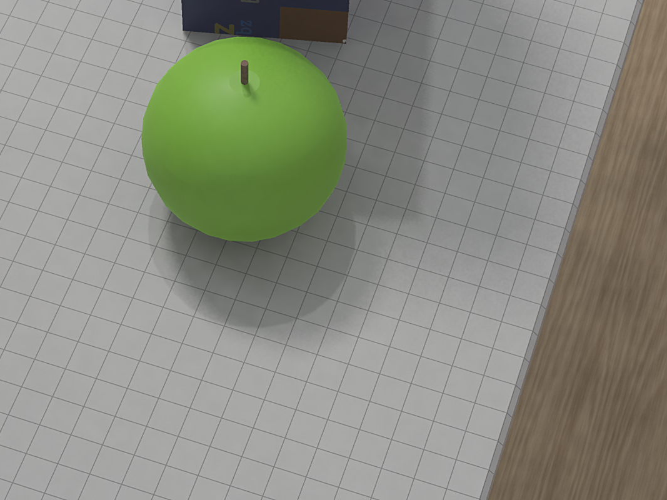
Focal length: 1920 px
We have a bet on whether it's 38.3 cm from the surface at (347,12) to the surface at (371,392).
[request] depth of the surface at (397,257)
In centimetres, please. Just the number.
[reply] 68.2
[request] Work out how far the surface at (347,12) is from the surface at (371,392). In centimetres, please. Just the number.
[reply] 15.1
